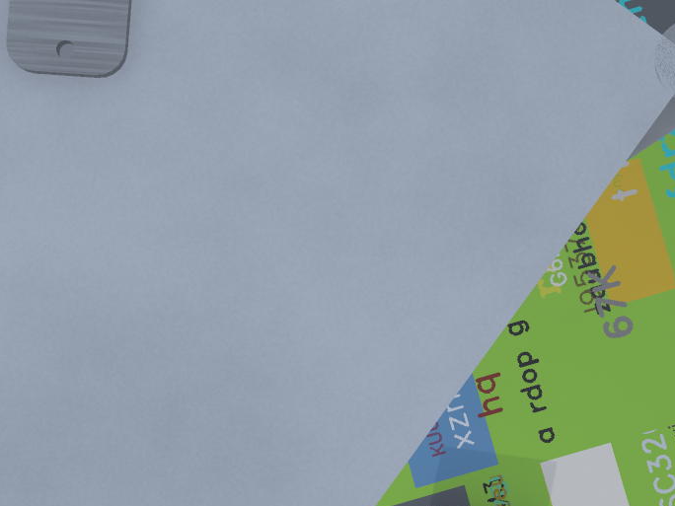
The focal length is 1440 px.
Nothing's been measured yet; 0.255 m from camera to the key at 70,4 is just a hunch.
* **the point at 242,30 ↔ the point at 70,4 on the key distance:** 0.038 m
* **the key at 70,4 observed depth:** 0.32 m
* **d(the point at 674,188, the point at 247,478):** 0.664 m
